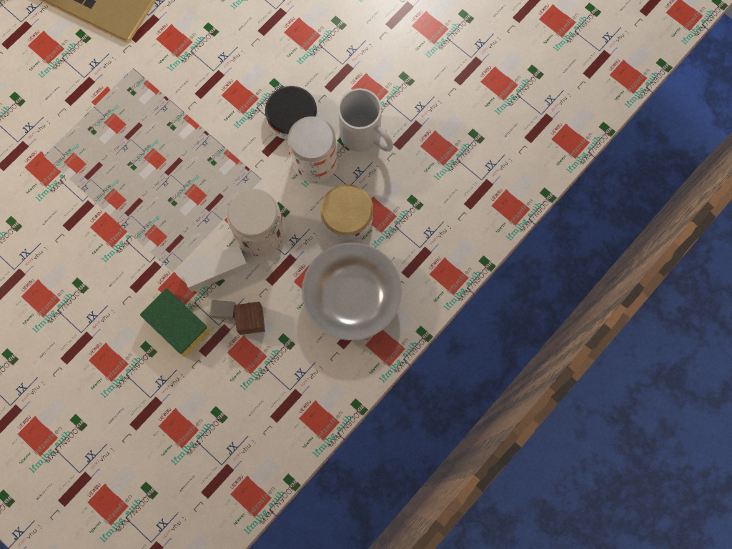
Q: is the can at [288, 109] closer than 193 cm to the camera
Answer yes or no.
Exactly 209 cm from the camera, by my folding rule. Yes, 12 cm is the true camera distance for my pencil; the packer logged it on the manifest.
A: No.
